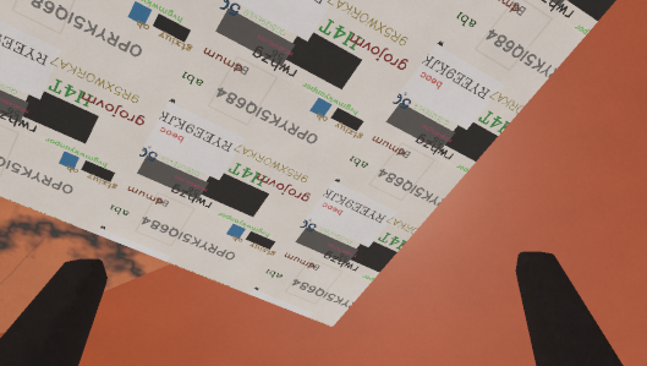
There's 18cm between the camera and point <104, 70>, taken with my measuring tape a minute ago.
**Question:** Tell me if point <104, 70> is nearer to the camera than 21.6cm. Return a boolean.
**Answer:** True

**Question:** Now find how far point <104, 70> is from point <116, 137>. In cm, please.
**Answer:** Approximately 2.1cm.

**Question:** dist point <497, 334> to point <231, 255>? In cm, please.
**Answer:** Approximately 10.1cm.

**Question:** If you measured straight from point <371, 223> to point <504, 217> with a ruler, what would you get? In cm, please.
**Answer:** Approximately 4.3cm.

